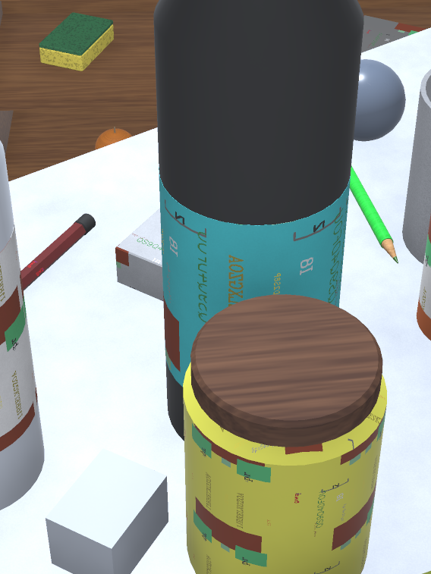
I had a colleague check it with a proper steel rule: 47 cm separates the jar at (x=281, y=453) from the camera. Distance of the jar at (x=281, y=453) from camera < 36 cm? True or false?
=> false
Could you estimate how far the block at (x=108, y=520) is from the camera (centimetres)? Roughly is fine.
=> 54 cm
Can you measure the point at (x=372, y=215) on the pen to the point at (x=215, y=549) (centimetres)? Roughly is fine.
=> 30 cm
